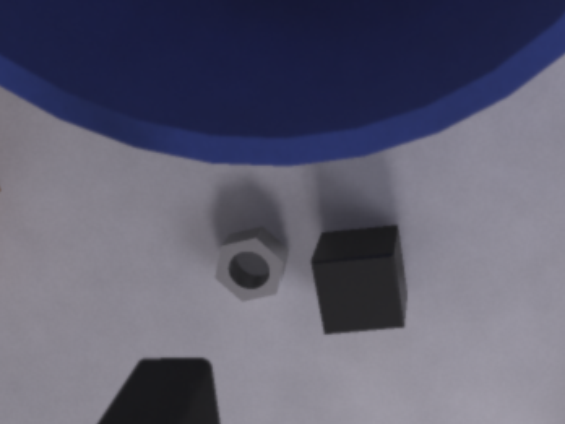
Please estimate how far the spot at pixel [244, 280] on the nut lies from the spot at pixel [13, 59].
13.2 cm
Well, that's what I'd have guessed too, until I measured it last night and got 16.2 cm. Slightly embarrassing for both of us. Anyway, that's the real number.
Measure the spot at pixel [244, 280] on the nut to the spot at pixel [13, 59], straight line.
16.2 cm
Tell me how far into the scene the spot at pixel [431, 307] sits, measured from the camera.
26.1 cm
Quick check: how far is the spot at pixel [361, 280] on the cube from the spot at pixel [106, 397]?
11.2 cm
